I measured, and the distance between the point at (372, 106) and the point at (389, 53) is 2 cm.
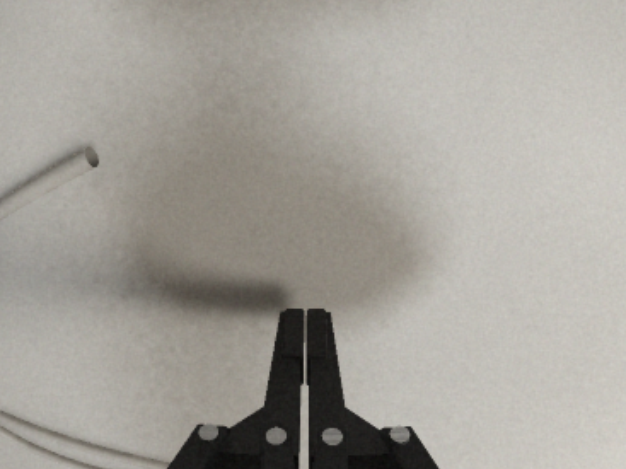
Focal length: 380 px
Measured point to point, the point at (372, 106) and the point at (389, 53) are 2 cm apart.
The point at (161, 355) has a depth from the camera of 18.2 cm.
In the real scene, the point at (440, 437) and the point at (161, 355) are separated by 19.8 cm, point to point.
